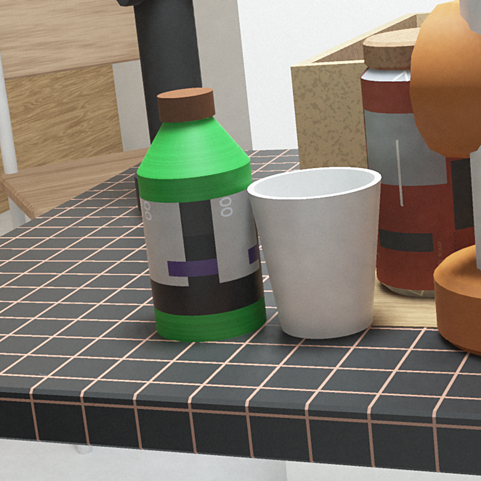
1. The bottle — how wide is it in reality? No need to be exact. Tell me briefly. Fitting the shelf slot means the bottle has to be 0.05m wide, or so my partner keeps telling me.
Measured across, the bottle comes to 0.06m.
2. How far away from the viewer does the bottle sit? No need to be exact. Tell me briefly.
The distance from the camera to the bottle is 0.68m.
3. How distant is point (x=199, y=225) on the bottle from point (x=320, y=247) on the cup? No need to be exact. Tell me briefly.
The distance from point (x=320, y=247) on the cup to point (x=199, y=225) on the bottle is 0.06m.
